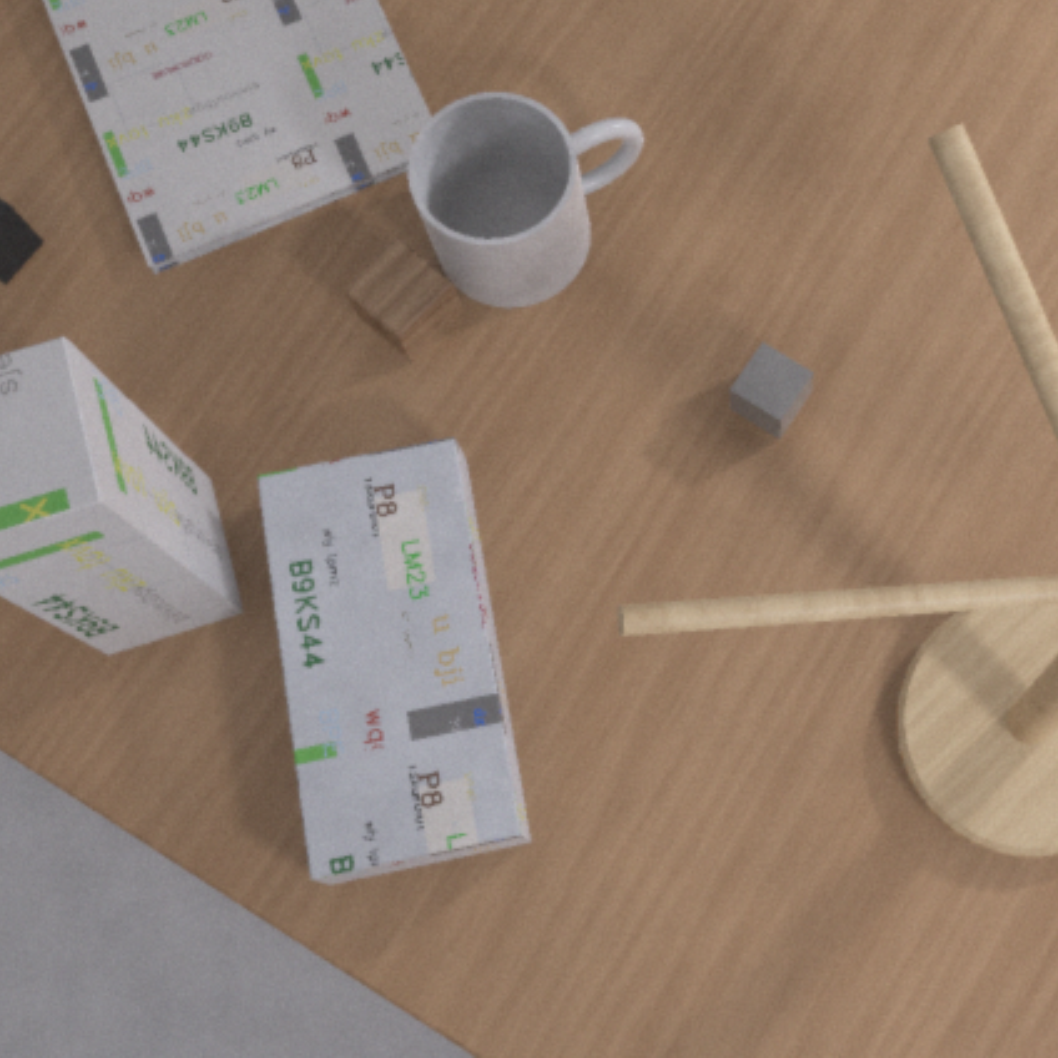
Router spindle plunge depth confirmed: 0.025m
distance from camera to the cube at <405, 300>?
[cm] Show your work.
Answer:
Real size ~ 4.7 cm
Edge pixels: (371, 265), (439, 333)
Apparent size = sqrt((439 - 371)**2 + (333 - 265)**2) = 96 px
Focal length ~ 1760 px
Distance = focal length * real size / apparent size = 1760 * 4.7 / 96 = 86.2 cm
